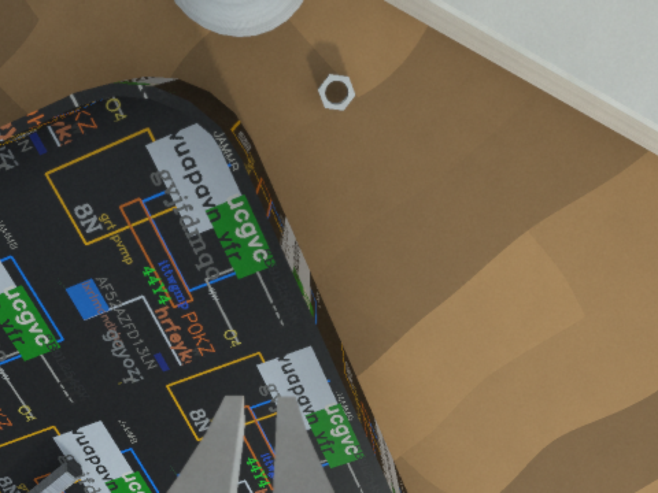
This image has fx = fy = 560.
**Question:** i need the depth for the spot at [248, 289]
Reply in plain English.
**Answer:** The camera is separated from the spot at [248, 289] by 18.8 centimeters.

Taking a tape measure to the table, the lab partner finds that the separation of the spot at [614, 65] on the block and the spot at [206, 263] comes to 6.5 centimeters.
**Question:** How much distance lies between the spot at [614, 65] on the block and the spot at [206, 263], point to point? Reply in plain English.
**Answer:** The spot at [614, 65] on the block and the spot at [206, 263] are 6.5 centimeters apart.

